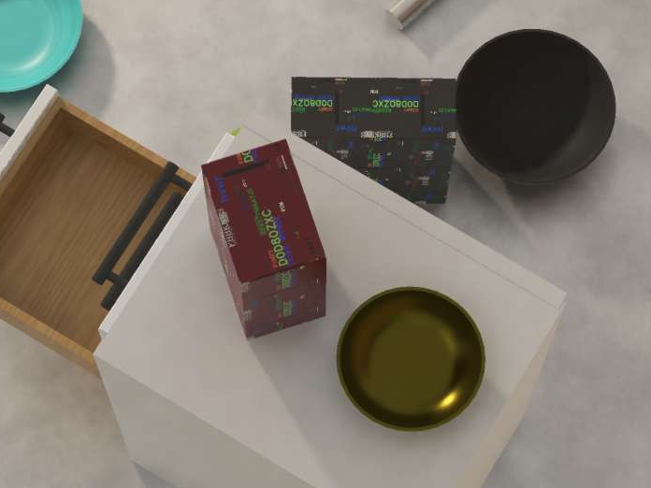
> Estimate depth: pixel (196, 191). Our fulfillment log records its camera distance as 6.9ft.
6.9ft
